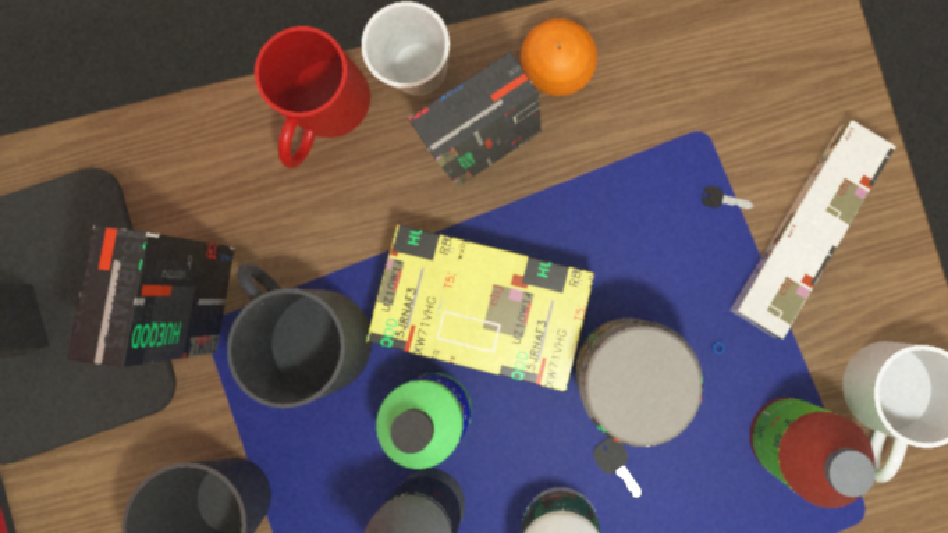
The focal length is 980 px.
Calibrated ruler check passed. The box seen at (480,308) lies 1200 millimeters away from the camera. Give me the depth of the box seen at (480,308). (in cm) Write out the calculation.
Depth ≈ 120.0 cm (as stated)
There's nothing to calculate: the depth is 120.0 cm.
